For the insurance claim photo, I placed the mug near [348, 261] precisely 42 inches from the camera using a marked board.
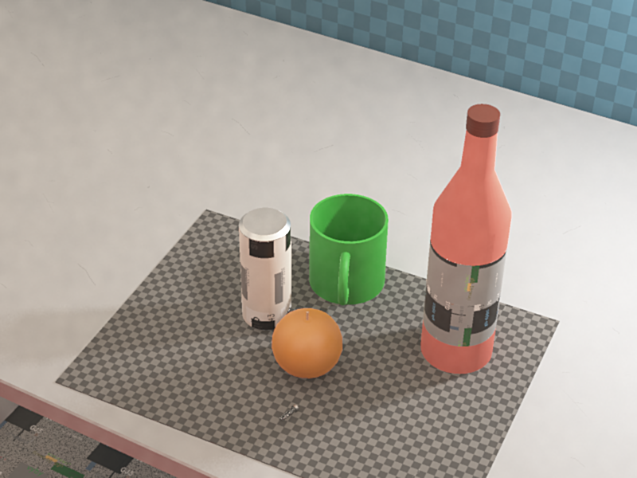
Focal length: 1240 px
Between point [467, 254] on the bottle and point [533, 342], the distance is 6.2 inches.
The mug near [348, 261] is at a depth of 42 inches.
